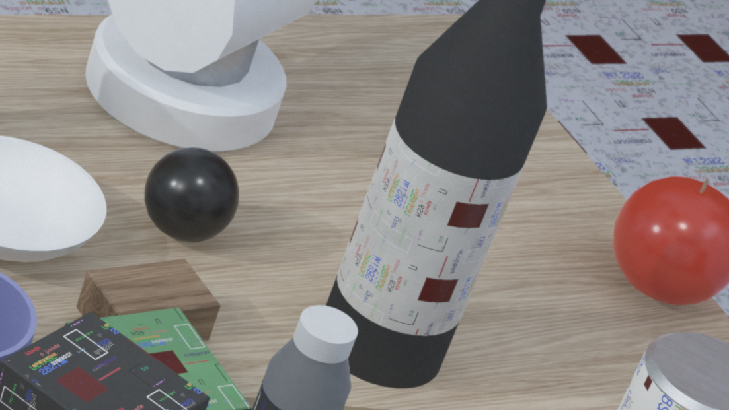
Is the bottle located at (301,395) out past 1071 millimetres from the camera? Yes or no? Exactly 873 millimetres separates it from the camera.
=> no
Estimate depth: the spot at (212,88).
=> 1108 millimetres
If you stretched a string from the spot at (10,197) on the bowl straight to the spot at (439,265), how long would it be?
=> 205 millimetres
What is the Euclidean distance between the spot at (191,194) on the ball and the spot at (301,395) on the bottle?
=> 170 millimetres
